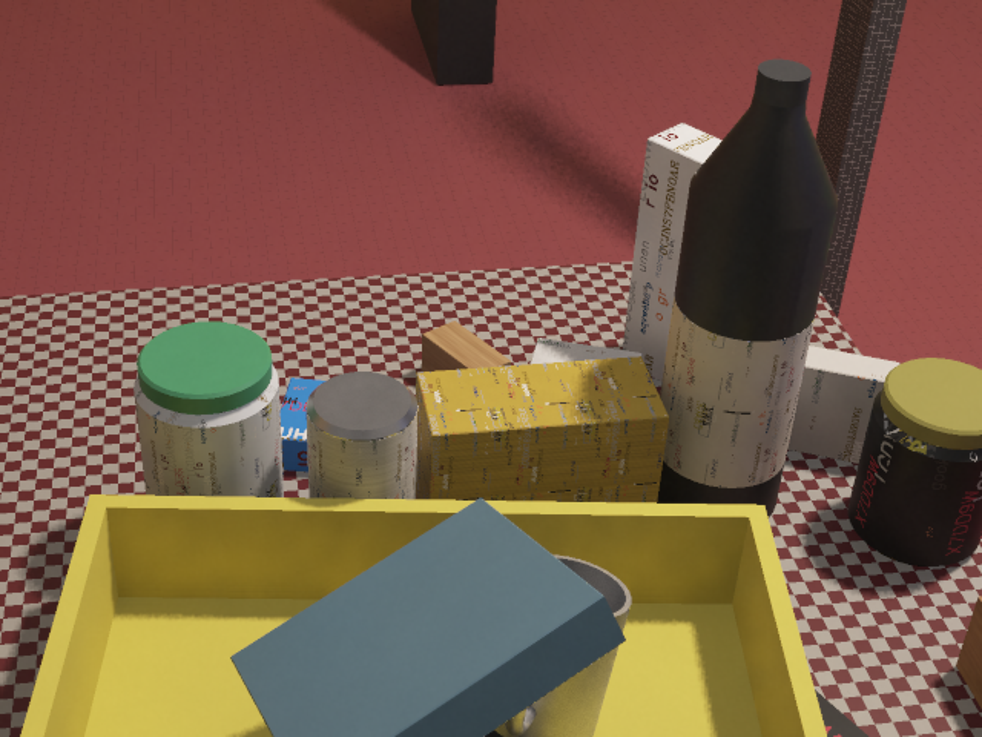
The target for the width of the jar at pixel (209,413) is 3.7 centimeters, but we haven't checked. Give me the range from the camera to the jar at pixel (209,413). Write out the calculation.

Actual size: about 8.2 cm
Endpoints: (136, 413), (277, 407)
Size in pixels = sqrt((277 - 136)^2 + (413 - 407)^2) = 141 px
Focal length: about 1490 px
Distance from the camera = focal length * actual size / size in pixels = 1490 * 8.2 / 141 = 86.7 cm
